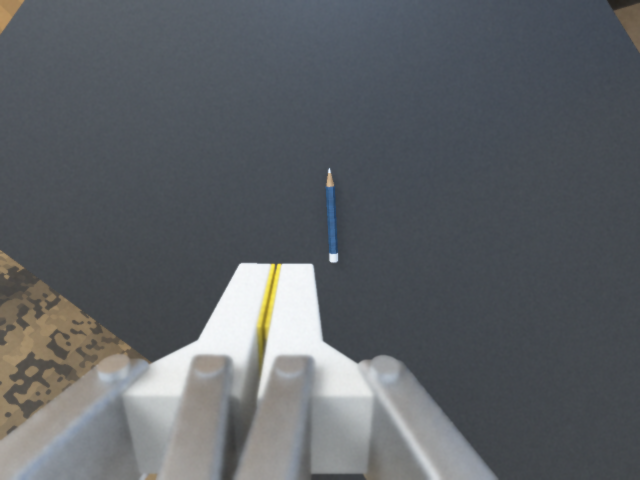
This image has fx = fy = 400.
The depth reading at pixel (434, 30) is 342 millimetres.
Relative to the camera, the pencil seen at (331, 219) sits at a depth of 388 millimetres.
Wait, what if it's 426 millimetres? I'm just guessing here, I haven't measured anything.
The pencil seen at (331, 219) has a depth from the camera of 388 millimetres.
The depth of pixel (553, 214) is 399 millimetres.
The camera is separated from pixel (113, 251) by 402 millimetres.
